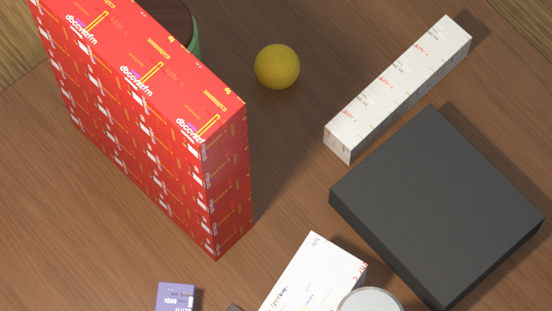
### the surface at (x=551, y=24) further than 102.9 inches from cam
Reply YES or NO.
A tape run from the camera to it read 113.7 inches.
YES

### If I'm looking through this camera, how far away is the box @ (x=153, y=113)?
54.2 inches

